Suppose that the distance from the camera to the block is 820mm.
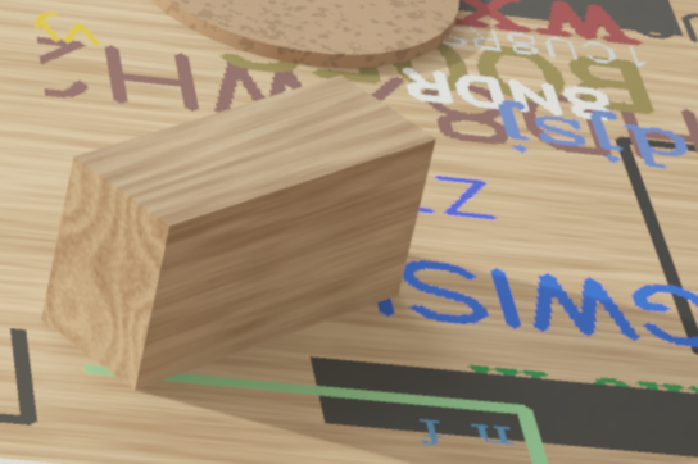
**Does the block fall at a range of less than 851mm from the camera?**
Yes

